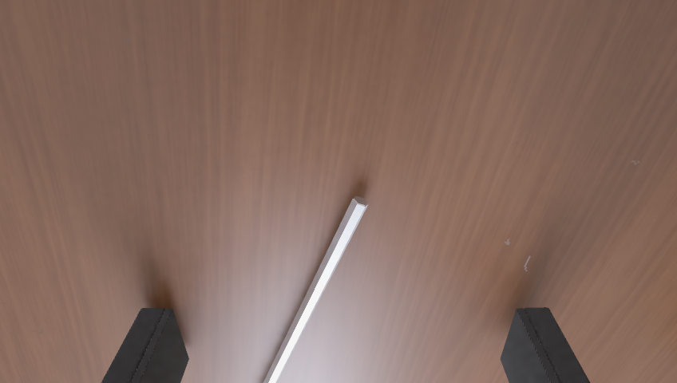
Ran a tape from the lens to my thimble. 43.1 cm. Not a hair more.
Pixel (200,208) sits 9 cm from the camera.
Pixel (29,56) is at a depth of 7.2 cm.
